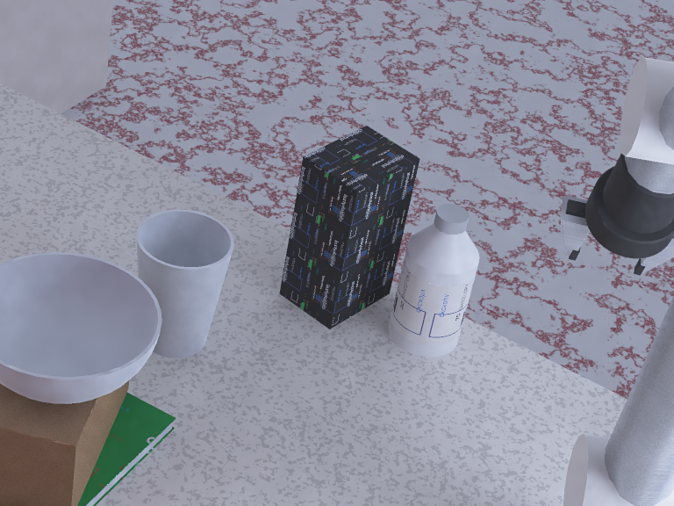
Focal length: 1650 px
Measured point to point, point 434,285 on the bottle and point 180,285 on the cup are 23.8 centimeters apart.
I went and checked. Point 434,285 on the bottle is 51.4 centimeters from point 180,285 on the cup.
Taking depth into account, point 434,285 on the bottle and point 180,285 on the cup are 51.4 centimeters apart.
